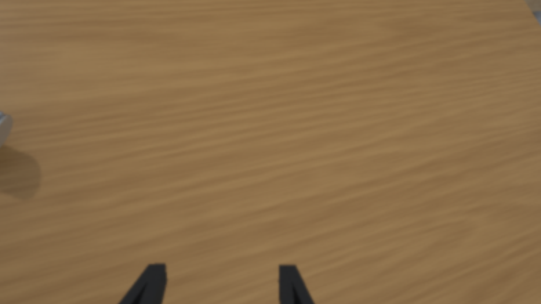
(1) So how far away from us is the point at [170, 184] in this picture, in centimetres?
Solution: 19.6 centimetres
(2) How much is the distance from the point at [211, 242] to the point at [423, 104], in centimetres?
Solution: 15.9 centimetres
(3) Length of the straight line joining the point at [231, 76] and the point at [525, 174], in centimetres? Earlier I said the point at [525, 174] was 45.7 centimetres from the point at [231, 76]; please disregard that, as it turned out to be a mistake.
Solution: 19.4 centimetres
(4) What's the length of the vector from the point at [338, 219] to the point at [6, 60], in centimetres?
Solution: 17 centimetres
